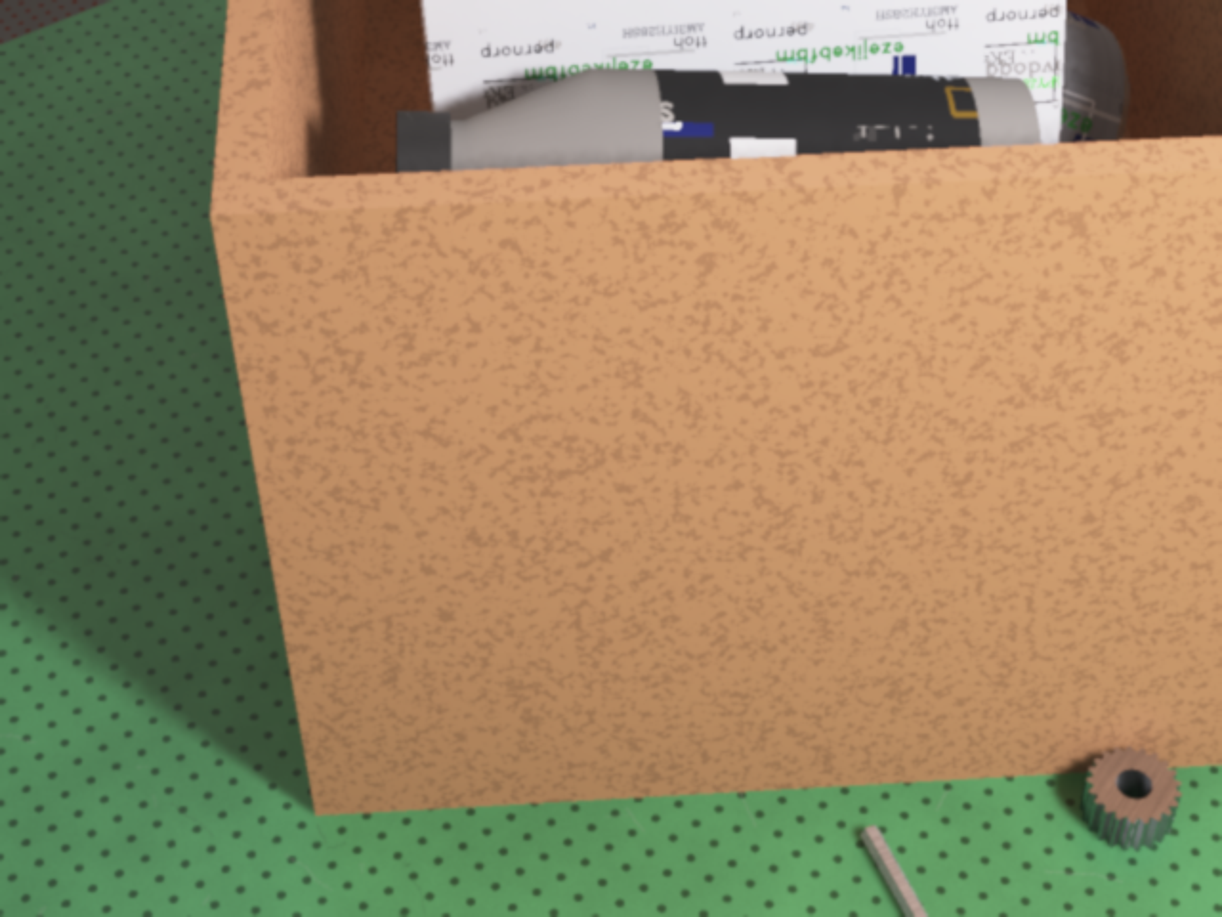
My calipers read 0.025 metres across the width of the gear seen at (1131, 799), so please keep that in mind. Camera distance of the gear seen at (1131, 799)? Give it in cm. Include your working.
Actual span = 2.5 cm (given)
Opposite edges: (1086, 786), (1175, 812)
Span in the image = sqrt((1175 - 1086)^2 + (812 - 786)^2) = 93 px
Focal length ≈ 2290 px
Depth = focal length * actual span / span in the image = 2290 * 2.5 / 93 = 61.6 cm
